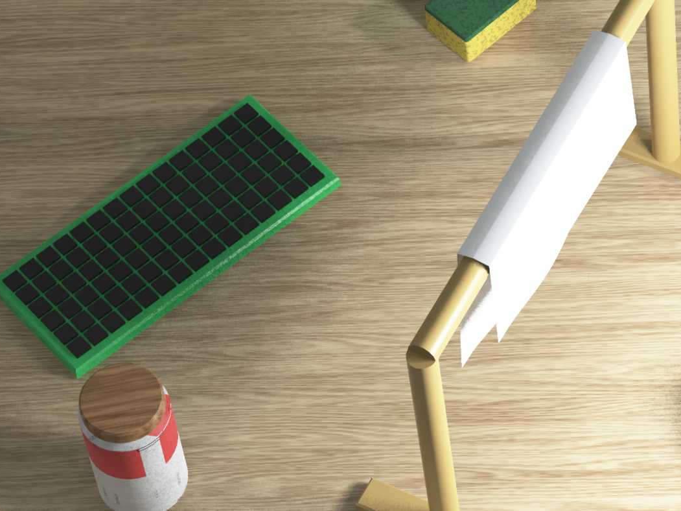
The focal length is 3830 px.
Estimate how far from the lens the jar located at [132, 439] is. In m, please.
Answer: 3.17 m
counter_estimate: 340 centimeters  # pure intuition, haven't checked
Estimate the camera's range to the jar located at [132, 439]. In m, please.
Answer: 3.17 m
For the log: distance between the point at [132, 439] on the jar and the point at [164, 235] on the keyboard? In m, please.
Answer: 0.3 m
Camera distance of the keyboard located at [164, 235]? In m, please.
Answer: 3.41 m
